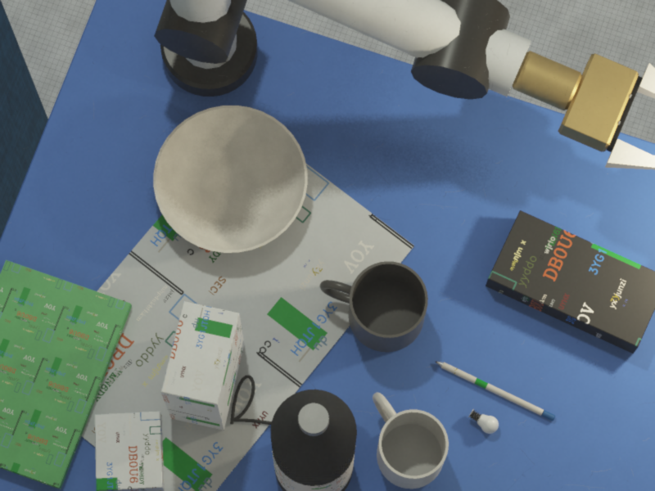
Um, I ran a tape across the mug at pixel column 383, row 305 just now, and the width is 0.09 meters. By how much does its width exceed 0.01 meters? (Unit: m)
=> It works out to 0.08 meters.
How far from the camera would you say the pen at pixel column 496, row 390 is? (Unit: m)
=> The camera is 2.17 meters from the pen at pixel column 496, row 390.
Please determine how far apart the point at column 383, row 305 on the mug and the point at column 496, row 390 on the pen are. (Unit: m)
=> 0.15 meters
